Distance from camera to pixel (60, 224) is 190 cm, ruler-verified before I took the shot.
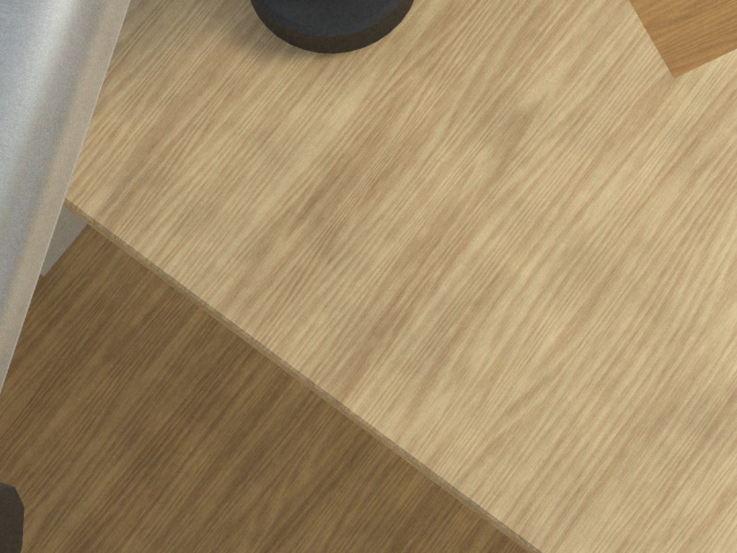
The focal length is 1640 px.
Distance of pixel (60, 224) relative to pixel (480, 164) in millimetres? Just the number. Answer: 821
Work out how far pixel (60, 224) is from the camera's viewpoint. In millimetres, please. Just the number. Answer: 1900
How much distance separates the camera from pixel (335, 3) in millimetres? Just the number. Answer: 1200
